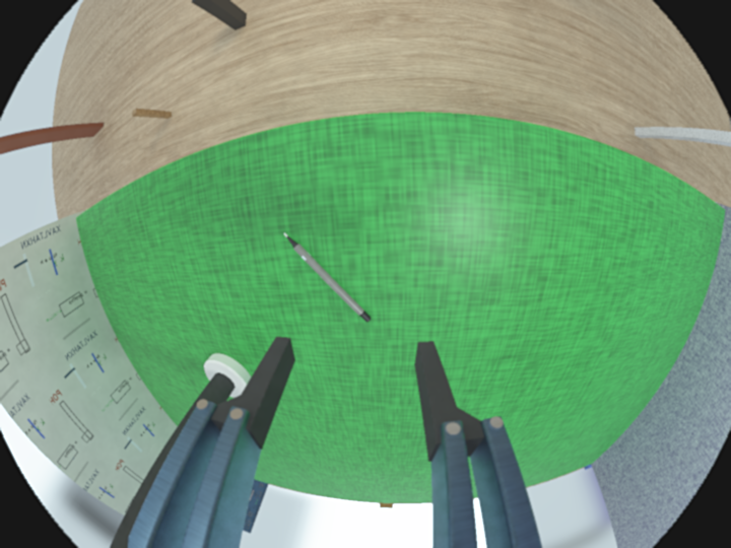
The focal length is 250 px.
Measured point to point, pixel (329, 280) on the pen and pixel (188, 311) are 10 in apart.
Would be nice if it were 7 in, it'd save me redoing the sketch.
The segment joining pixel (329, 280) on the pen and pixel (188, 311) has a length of 10 in.
